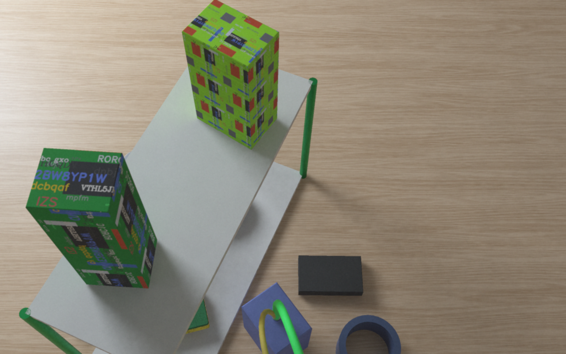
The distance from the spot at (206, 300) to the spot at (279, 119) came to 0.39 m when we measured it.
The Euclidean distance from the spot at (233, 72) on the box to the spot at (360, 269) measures 0.527 m.
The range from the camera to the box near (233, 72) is 0.778 m.
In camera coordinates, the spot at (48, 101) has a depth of 1.348 m.
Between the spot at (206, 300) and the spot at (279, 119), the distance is 0.39 m.
